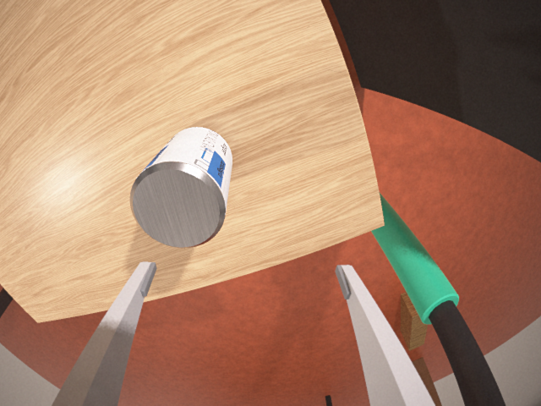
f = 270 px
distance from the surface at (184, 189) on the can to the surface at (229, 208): 14 cm
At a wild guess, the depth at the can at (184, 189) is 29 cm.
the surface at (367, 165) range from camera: 30 cm
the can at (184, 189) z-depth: 18 cm
